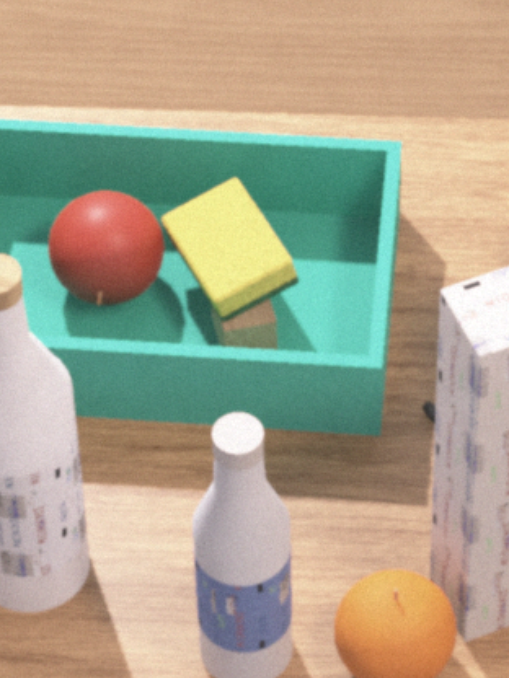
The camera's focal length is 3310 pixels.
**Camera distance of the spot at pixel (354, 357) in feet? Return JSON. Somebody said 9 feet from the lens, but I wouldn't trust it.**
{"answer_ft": 7}

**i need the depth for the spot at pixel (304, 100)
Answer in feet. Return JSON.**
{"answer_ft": 11}

